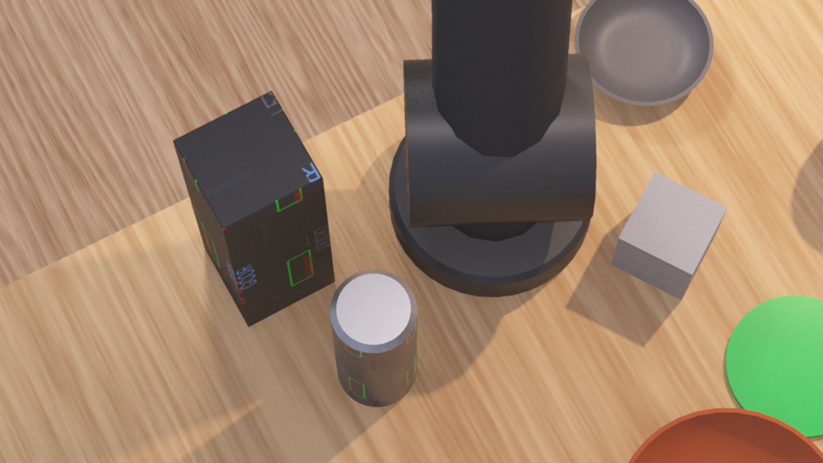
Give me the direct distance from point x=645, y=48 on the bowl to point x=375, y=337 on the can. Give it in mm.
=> The Euclidean distance from point x=645, y=48 on the bowl to point x=375, y=337 on the can measures 340 mm.
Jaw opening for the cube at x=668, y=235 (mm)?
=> Edge to edge, the cube at x=668, y=235 spans 54 mm.
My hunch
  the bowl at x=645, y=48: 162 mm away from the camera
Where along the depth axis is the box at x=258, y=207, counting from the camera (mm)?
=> The box at x=258, y=207 sits 1146 mm from the camera.
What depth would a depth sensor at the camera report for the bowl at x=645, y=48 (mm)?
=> Along the camera's viewing axis, the bowl at x=645, y=48 is 1389 mm out.
